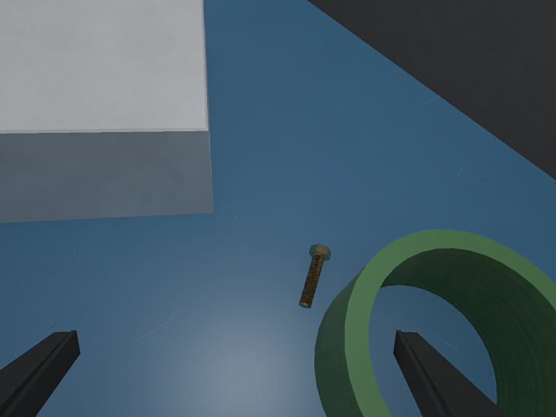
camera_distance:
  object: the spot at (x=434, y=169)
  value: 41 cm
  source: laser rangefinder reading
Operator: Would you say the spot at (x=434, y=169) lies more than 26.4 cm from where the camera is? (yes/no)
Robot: yes
